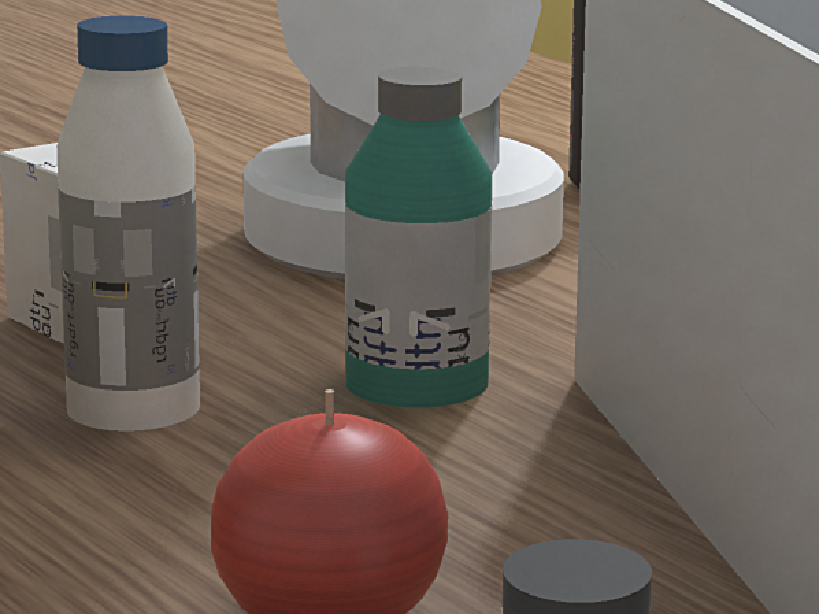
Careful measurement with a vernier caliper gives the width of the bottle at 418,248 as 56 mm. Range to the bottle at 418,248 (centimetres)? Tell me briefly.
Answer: The bottle at 418,248 has a depth from the camera of 87.6 centimeters.
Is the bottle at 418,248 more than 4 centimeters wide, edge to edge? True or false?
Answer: true
